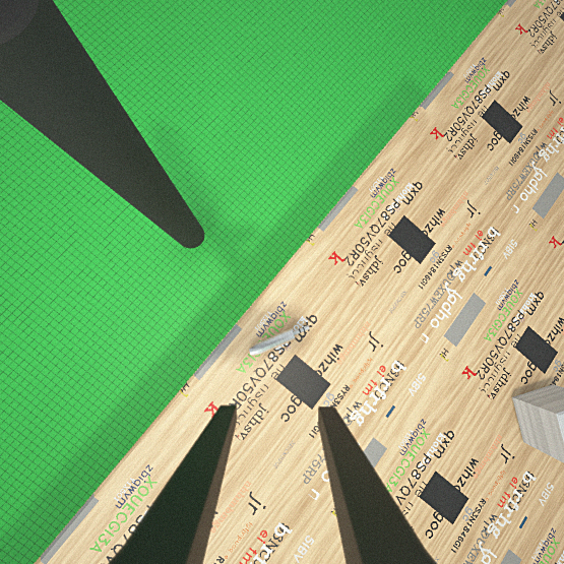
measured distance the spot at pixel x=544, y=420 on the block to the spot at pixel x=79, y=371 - 100.2 centimetres
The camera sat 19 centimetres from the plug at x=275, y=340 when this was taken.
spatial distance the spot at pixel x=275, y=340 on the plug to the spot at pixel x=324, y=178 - 83.8 centimetres
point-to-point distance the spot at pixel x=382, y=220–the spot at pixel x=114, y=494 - 29.4 centimetres
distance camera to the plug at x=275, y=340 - 19 centimetres
